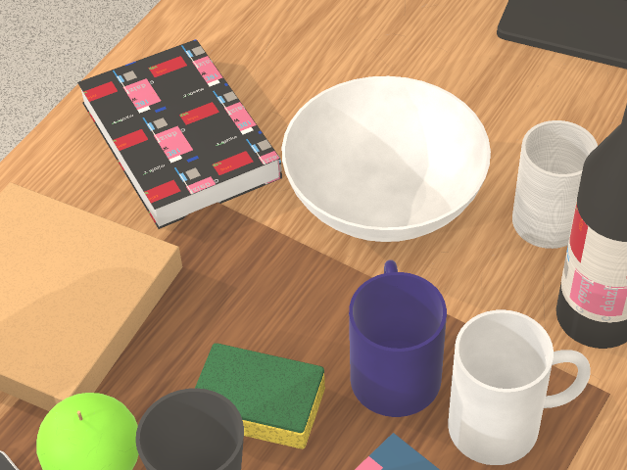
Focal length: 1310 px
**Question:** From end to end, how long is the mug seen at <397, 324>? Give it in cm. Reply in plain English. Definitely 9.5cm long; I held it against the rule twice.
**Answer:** The stated value is 9.5 cm.

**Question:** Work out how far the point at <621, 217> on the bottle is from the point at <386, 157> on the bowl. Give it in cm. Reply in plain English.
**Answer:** It comes to 24.9 cm.

